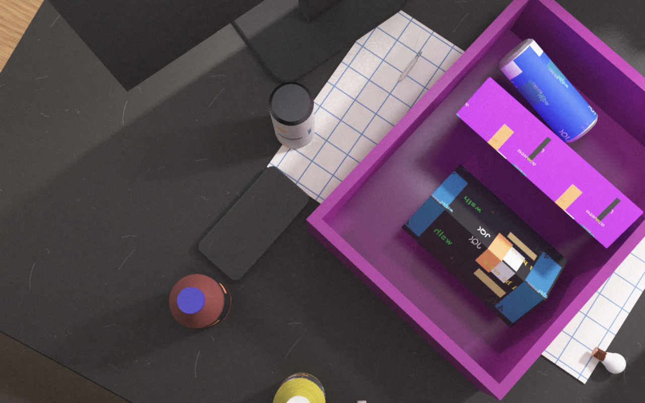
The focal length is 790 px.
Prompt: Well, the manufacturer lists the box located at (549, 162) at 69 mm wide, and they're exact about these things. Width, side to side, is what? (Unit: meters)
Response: 0.069 meters.

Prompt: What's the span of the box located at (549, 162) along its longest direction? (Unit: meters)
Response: 0.283 meters.

